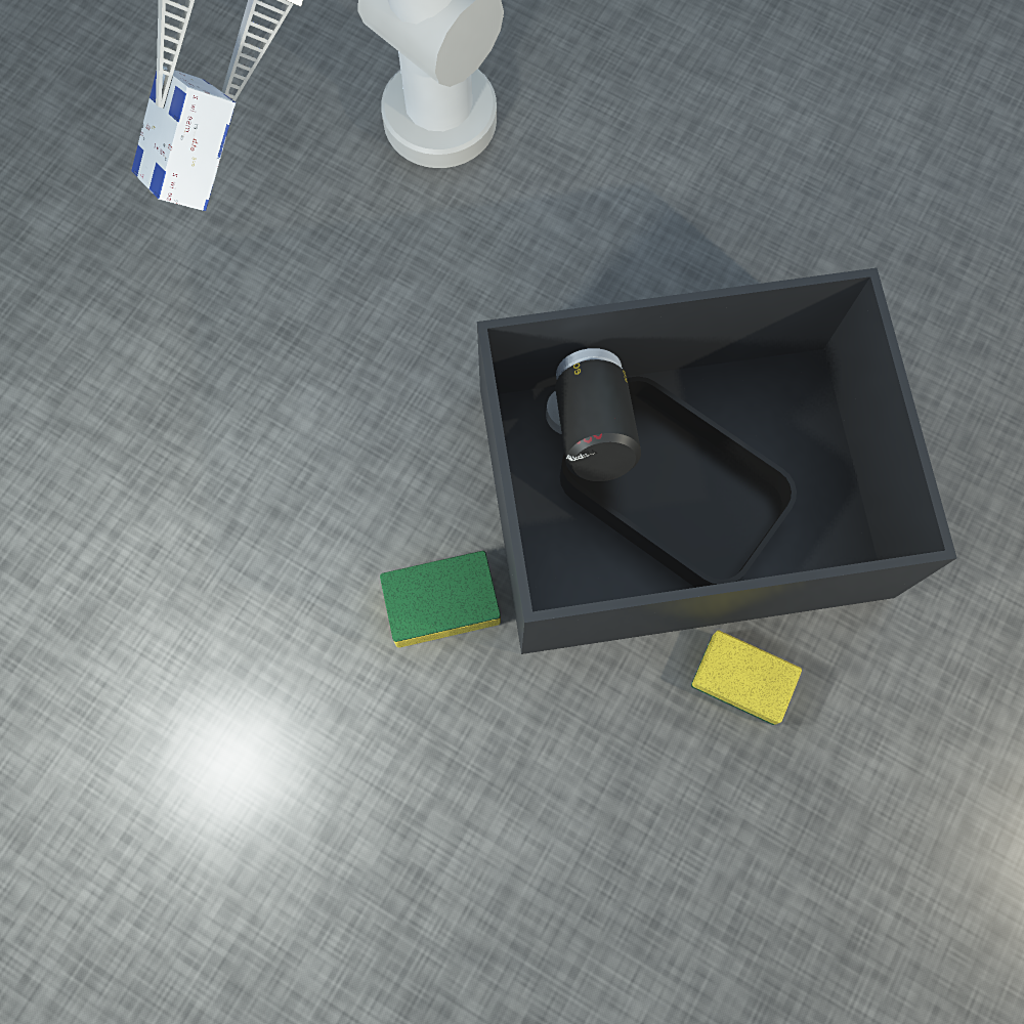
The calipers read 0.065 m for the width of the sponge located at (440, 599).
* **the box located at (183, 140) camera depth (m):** 0.804
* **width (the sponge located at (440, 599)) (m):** 0.065
